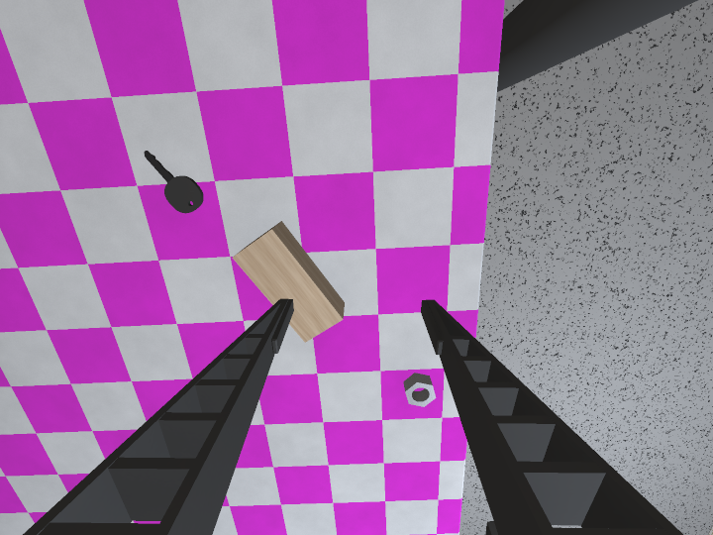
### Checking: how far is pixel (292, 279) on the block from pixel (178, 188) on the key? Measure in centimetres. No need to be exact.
11 cm

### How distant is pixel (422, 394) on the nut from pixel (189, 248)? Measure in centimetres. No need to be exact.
24 cm

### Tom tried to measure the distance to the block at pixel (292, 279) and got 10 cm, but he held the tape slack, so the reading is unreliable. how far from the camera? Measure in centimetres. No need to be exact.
23 cm

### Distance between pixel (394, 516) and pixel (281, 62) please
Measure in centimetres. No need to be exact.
46 cm

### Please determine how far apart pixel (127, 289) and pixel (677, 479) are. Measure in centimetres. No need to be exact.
228 cm

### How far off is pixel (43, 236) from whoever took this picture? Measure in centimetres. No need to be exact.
25 cm

